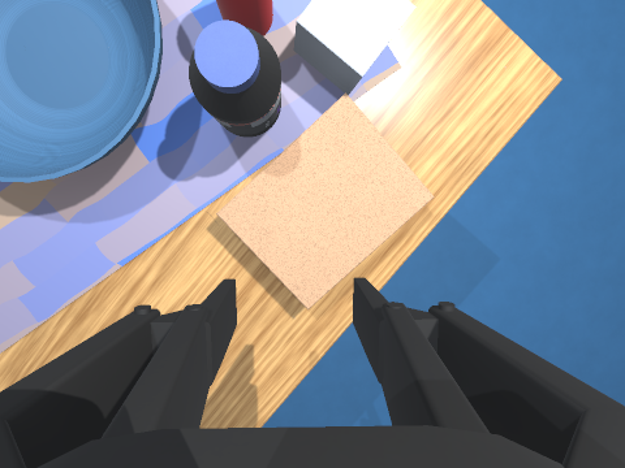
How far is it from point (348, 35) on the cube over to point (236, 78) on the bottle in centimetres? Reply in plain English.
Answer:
Measured in 3D, the distance from point (348, 35) on the cube to point (236, 78) on the bottle is 9.2 centimeters.
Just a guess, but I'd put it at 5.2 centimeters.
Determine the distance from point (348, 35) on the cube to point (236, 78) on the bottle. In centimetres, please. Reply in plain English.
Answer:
The vector from point (348, 35) on the cube to point (236, 78) on the bottle has a length of 9.2 centimeters.
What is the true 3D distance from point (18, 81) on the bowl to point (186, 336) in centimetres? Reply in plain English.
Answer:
Point (18, 81) on the bowl and point (186, 336) are 28.5 centimeters apart.
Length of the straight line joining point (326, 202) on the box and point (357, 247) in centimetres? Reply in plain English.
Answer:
Between point (326, 202) on the box and point (357, 247), the distance is 4 centimeters.
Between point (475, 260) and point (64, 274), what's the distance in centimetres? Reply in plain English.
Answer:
Taking depth into account, point (475, 260) and point (64, 274) are 100.6 centimeters apart.
